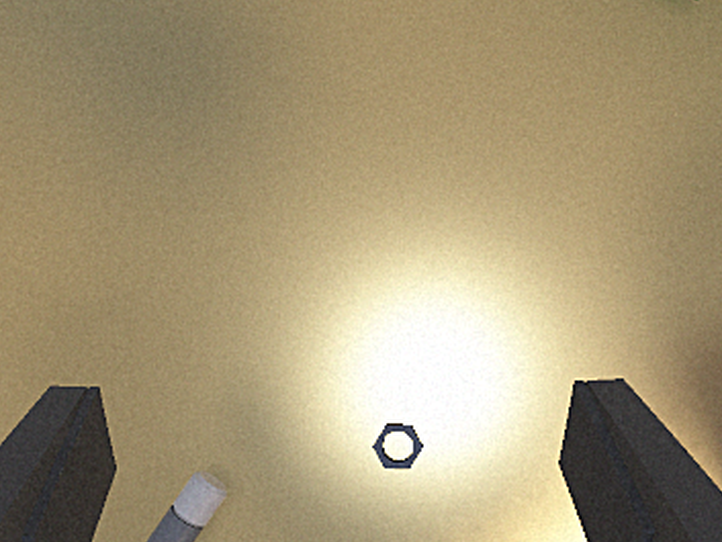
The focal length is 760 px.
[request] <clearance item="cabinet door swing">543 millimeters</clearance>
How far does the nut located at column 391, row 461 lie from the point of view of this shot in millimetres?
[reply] 162 millimeters
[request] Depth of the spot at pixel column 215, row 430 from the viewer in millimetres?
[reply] 171 millimeters
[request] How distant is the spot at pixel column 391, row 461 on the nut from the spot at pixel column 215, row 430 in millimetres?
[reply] 42 millimeters
